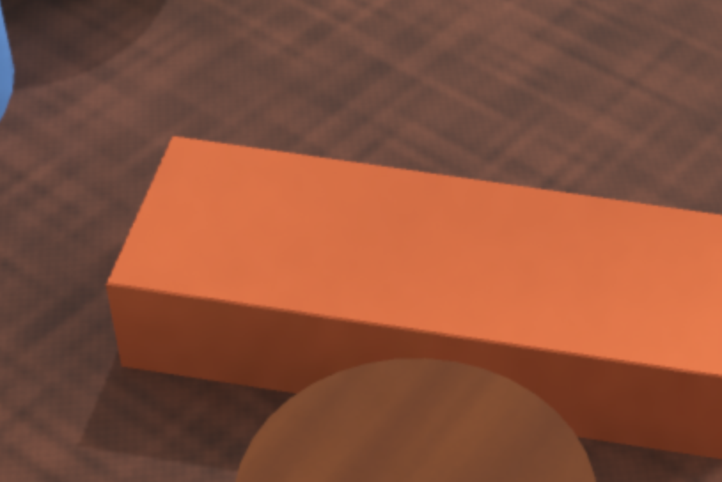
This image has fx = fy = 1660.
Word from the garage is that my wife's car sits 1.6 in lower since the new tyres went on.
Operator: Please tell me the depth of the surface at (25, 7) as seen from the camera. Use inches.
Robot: 16.8 in
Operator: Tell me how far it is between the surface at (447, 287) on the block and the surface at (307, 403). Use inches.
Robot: 3.8 in
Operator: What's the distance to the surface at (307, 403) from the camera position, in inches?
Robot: 9.1 in
